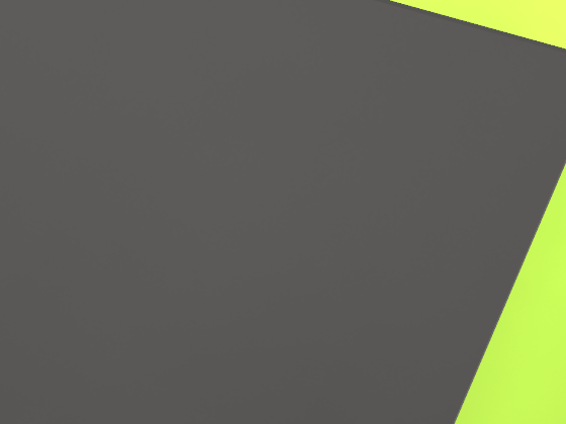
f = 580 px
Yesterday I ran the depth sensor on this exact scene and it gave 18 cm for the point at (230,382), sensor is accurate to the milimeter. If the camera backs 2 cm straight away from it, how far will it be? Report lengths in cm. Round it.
20 cm
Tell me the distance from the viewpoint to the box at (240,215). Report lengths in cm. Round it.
16 cm
